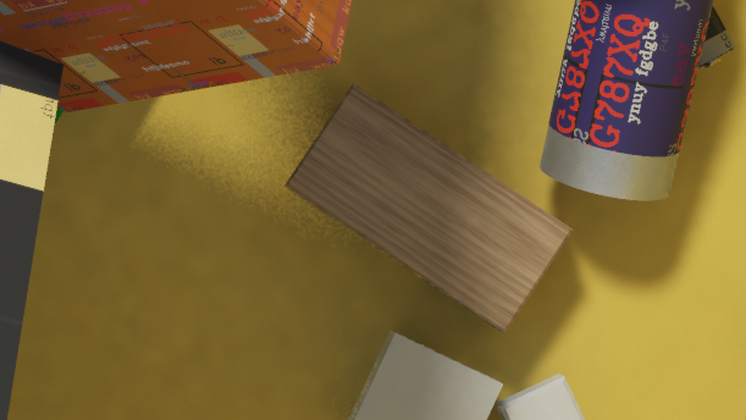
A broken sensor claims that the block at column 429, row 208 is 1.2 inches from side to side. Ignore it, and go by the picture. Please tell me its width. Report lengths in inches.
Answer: 1.6
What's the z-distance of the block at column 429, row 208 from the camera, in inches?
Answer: 40.5
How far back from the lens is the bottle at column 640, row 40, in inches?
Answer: 39.6
